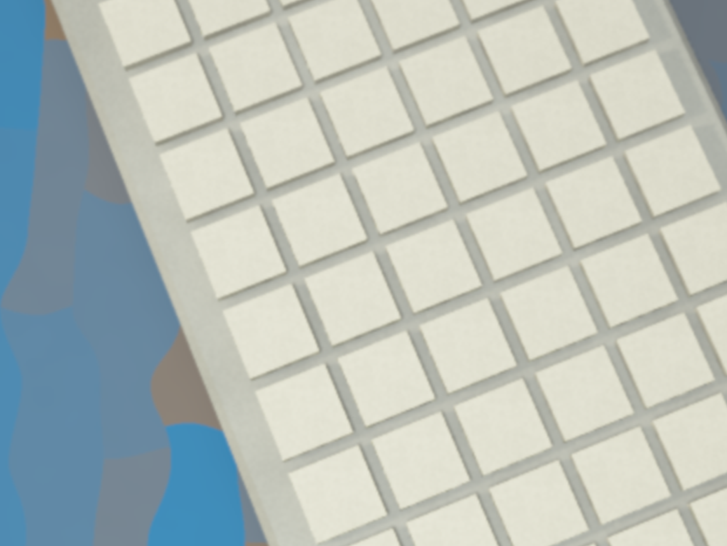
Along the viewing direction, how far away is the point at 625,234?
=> 0.345 metres
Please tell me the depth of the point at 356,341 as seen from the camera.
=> 0.339 metres
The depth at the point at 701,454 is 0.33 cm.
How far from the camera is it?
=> I think there's been a mix-up: it looks like 0.33 metres, not 0.33 cm.
